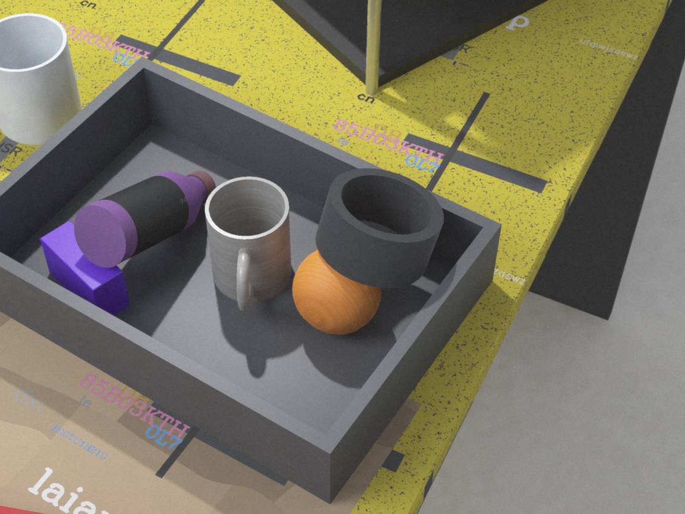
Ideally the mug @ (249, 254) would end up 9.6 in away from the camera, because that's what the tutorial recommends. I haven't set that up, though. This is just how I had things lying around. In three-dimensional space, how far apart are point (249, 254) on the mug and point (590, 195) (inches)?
40.7 in
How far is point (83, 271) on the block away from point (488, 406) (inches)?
43.5 in
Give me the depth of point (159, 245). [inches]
43.3 in
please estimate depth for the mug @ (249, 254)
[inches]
39.4 in
